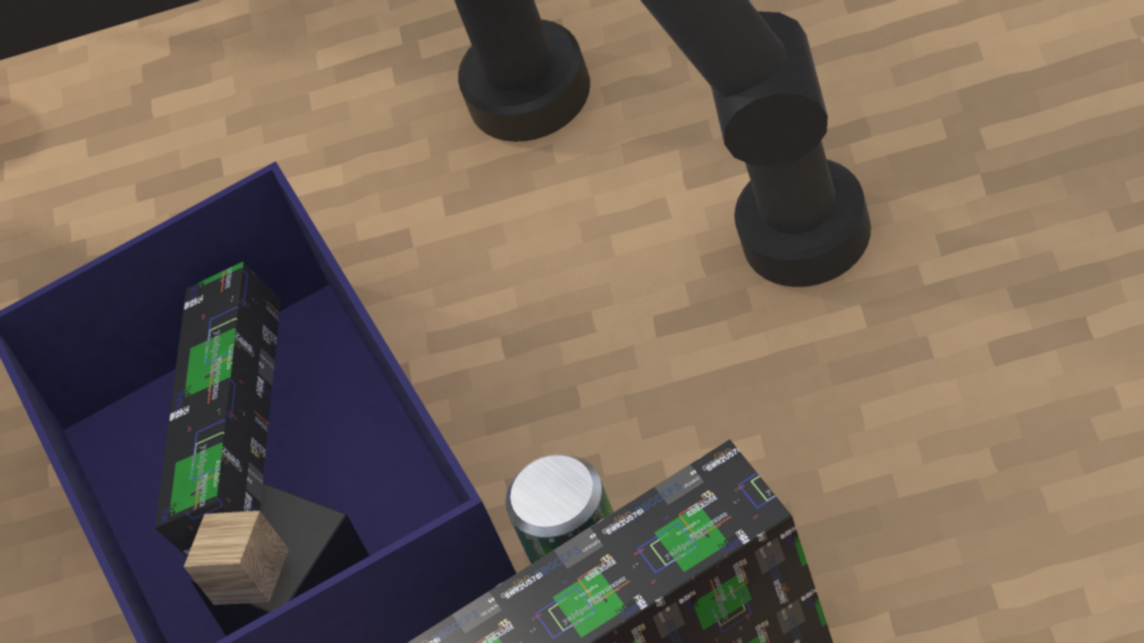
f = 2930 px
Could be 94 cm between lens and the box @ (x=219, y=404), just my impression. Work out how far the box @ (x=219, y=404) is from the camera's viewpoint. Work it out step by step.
Physical size: about 5.7 cm
Endpoints: (172, 404), (268, 416)
Apparent size = sqrt((268 - 172)^2 + (416 - 404)^2) = 97 px
Distance from the camera = focal length * physical size / apparent size = 2930 * 5.7 / 97 = 172.2 cm
